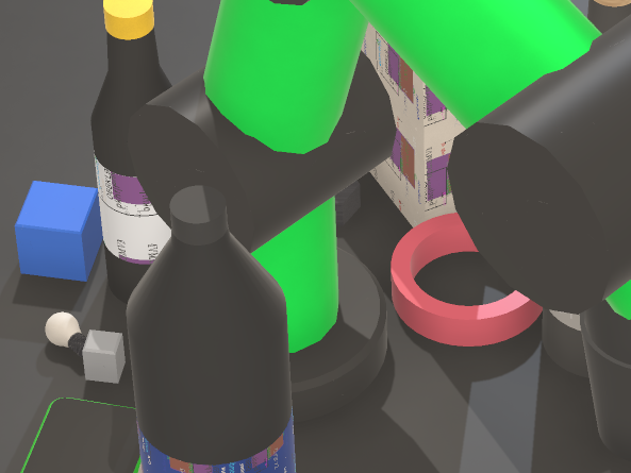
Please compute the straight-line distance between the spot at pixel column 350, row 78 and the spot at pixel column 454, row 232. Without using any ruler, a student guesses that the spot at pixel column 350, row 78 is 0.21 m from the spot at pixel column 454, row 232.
approx 0.26 m
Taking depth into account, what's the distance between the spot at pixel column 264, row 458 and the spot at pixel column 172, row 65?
It's about 0.54 m.
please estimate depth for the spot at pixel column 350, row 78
Approximately 1.95 m.
